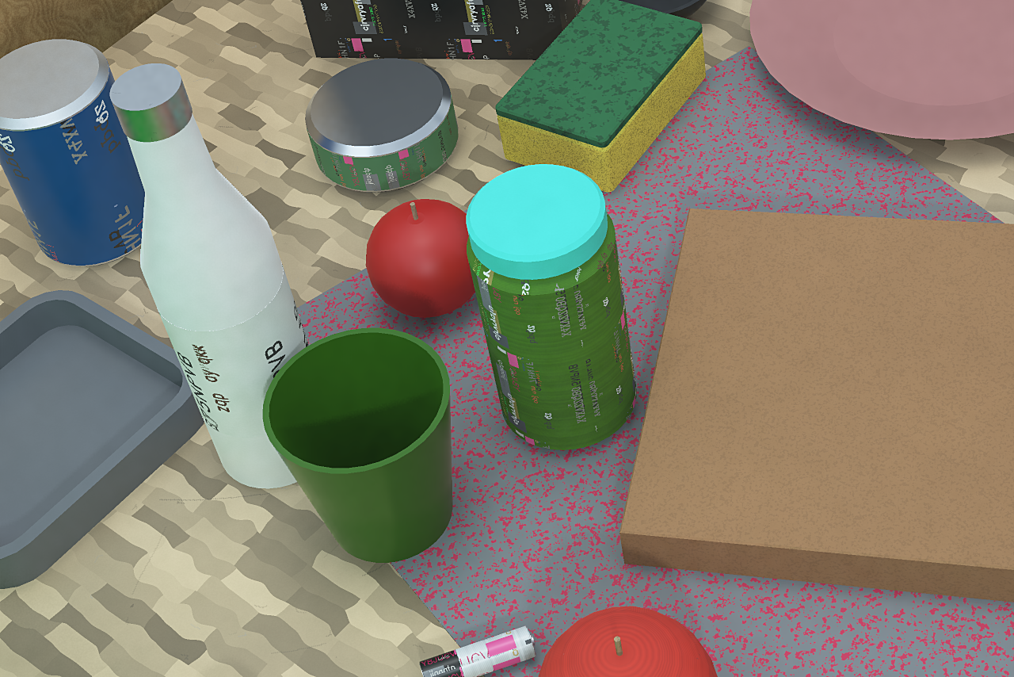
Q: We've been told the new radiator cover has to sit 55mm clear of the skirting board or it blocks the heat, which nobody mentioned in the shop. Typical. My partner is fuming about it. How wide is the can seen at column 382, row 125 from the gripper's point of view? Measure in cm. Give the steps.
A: Distance from the camera ≈ 100.7 cm
Opposite edges: (311, 143), (453, 107)
Span in pixels = √((453 - 311)² + (143 - 107)²) = 146 px
Focal length ≈ 1780 px
True span = distance from the camera × span in pixels / focal length = 100.7 × 146 / 1780 = 8.3 cm
